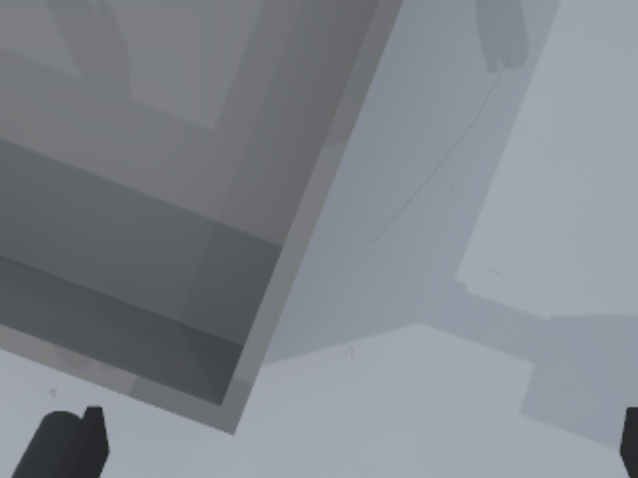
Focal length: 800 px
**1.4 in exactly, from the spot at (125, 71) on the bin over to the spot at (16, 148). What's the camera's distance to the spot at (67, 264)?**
8.7 in.

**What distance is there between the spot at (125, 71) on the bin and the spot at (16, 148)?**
1.4 in.

